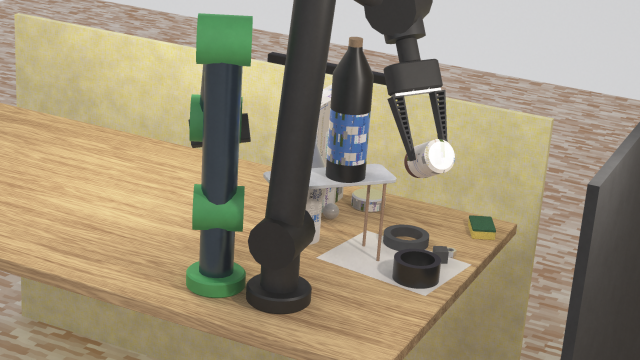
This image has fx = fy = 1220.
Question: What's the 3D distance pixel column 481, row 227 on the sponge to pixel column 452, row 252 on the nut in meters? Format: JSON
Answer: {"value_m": 0.15}

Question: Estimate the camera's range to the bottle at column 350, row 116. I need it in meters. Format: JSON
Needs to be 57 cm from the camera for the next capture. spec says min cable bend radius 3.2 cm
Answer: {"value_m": 2.59}

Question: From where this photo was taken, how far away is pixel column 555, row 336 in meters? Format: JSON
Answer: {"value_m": 4.21}

